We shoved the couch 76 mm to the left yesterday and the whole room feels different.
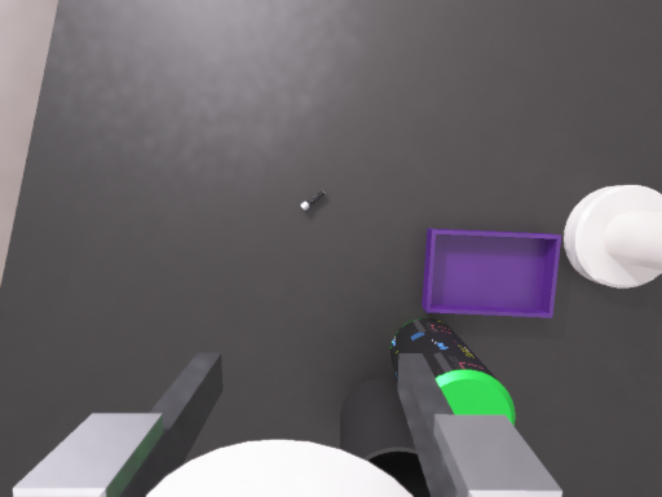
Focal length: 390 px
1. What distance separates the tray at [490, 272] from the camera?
Roughly 356 mm.
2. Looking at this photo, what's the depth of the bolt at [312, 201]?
Roughly 348 mm.
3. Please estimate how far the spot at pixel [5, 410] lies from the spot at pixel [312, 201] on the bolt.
Roughly 371 mm.
